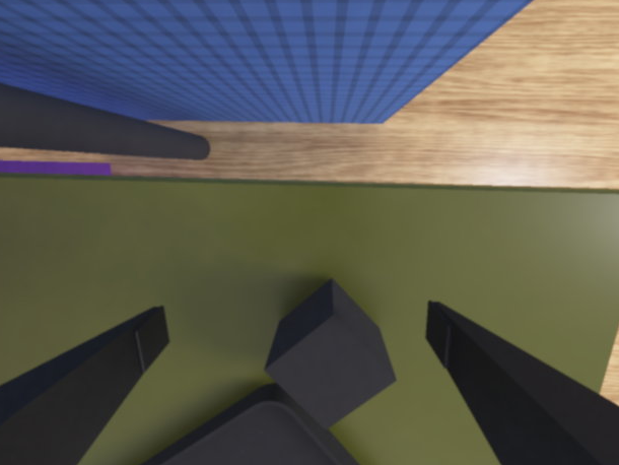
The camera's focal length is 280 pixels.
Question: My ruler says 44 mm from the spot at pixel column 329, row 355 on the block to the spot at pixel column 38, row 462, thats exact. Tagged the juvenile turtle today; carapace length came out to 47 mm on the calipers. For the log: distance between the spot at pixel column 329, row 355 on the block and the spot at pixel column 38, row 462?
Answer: 44 mm

